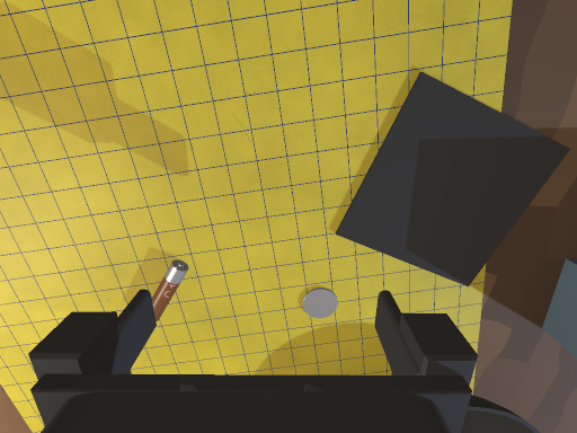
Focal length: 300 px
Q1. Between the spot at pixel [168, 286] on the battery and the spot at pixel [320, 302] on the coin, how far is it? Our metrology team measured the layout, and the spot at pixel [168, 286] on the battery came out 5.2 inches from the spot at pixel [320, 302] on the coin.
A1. 5.2 inches

